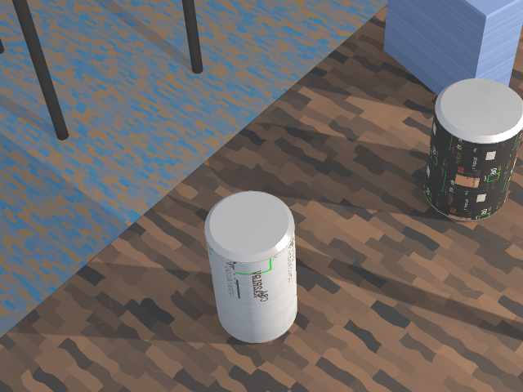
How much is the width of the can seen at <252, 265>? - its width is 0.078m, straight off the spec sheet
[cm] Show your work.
True size = 7.8 cm, as given
No estimate is needed, so the answer is 7.8 cm.
